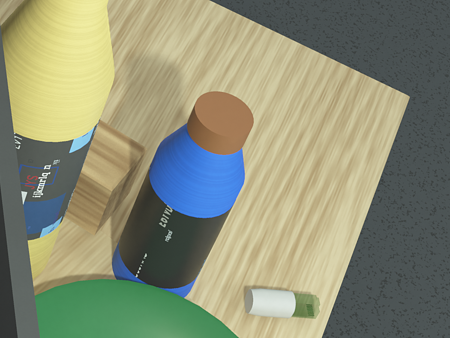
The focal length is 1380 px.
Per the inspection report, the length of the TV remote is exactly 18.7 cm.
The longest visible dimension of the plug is 4.1 cm.
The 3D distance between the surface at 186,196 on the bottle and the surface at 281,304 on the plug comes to 10.7 cm.
